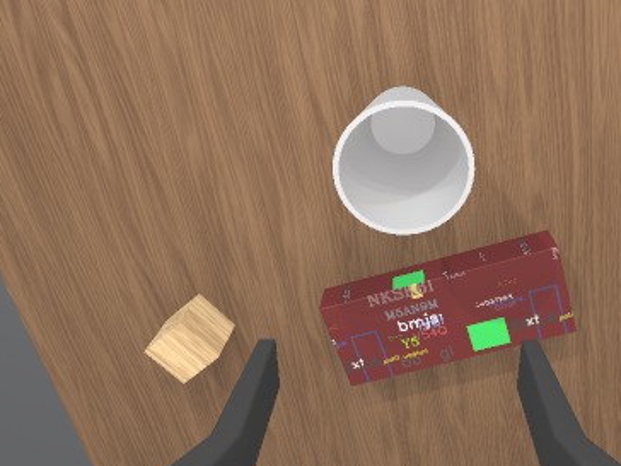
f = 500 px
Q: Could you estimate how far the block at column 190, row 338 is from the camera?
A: 15.9 in
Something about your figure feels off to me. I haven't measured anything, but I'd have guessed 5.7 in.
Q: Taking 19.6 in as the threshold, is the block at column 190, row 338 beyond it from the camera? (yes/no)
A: no
